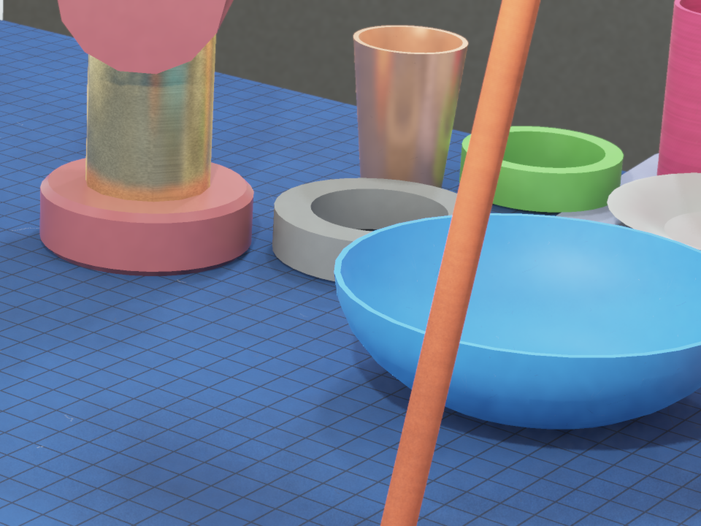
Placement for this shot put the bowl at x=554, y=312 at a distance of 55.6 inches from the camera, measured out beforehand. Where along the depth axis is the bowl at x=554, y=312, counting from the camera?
55.6 inches
